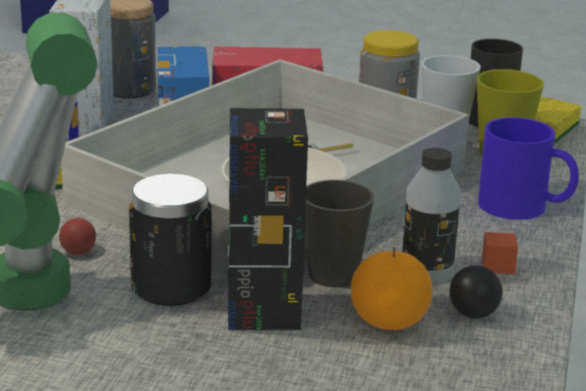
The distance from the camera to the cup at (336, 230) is 1281 mm.
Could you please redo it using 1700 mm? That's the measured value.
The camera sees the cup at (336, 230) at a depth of 1700 mm.
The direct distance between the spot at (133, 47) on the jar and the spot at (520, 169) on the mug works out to 788 mm.
